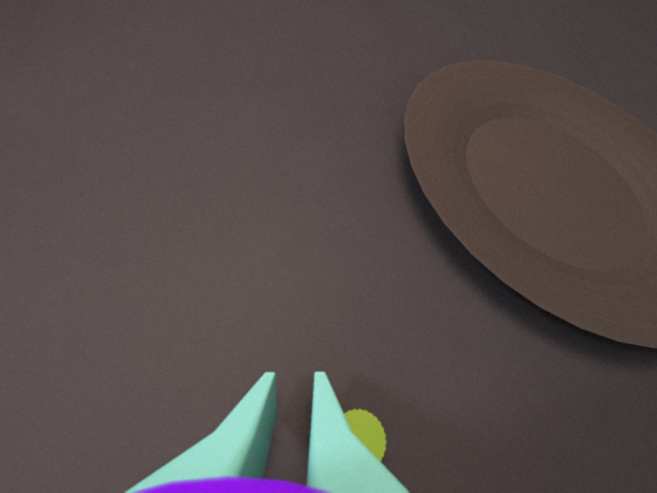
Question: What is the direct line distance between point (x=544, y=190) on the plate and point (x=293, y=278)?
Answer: roughly 0.168 metres

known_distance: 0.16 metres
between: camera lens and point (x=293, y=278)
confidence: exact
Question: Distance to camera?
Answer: It's 0.16 metres away.

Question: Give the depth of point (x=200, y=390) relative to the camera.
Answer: The camera is 0.13 metres from point (x=200, y=390).

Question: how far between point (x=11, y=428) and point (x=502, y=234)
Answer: 0.213 metres

